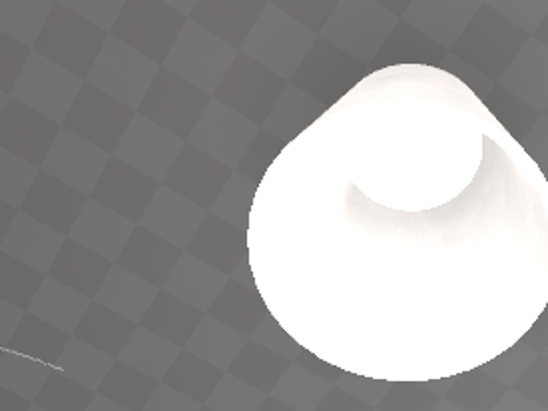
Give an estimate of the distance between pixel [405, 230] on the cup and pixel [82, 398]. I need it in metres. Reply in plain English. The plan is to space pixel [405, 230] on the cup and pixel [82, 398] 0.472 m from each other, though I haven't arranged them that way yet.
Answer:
Around 0.166 m, point to point.
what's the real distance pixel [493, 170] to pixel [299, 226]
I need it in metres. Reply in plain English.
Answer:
Estimated: 0.07 m.
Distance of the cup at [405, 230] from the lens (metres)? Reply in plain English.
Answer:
It's 0.277 m away.
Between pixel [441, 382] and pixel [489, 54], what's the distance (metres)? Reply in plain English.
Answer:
Straight line: 0.139 m.
